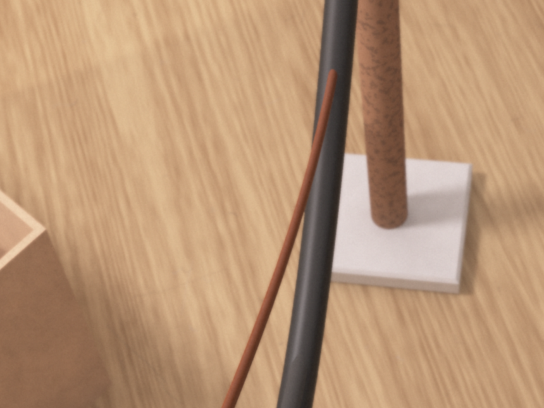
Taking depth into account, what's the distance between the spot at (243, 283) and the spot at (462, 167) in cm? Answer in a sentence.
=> As the crow flies, the spot at (243, 283) to the spot at (462, 167) is 14.9 centimeters.
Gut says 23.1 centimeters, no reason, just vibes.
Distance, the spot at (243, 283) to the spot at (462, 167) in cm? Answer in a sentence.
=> The spot at (243, 283) and the spot at (462, 167) are 14.9 centimeters apart.
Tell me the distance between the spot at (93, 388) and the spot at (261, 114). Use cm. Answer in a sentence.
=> From the spot at (93, 388) to the spot at (261, 114) it is 21.7 centimeters.
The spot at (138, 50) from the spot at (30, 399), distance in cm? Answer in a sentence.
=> Between the spot at (138, 50) and the spot at (30, 399), the distance is 28.7 centimeters.
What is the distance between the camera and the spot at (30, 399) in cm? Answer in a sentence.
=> The distance from the camera to the spot at (30, 399) is 79.1 centimeters.
